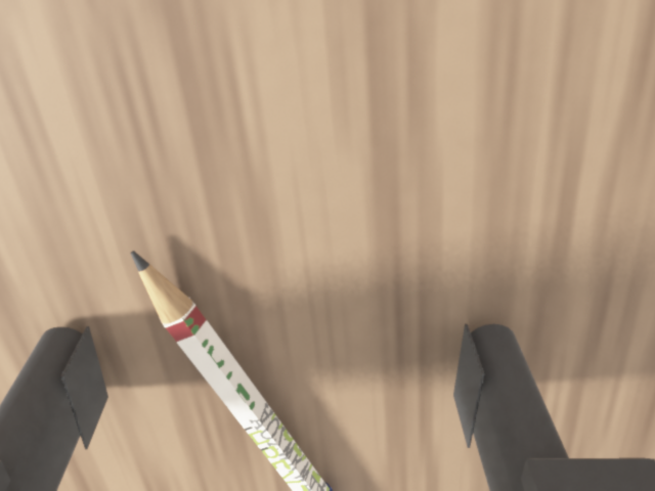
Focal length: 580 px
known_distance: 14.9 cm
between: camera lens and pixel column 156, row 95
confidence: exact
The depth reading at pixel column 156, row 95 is 14.9 cm.
